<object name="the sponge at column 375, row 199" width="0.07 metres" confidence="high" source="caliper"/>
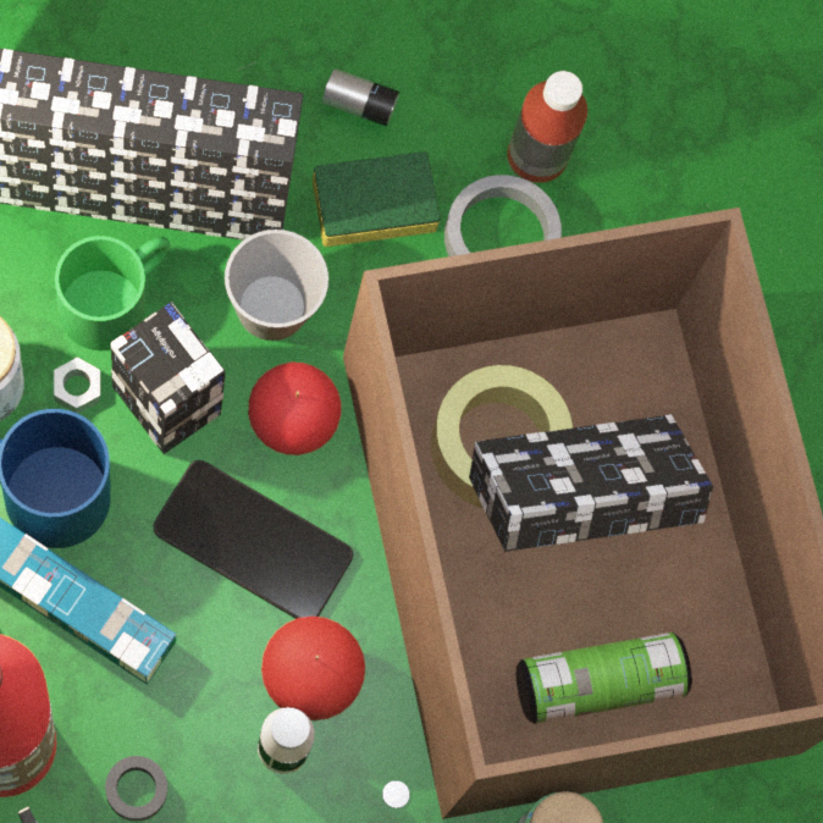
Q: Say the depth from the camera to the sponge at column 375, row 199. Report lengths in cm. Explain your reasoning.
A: True size = 7.0 cm, as given
Opposite edges: (370, 159), (381, 238)
Apparent size = √((381 − 370)² + (238 − 159)²) = 80 px
Focal length ≈ 2560 px
Distance from the camera = focal length × true size ÷ apparent size = 2560 × 7.0 ÷ 80 = 224.0 cm
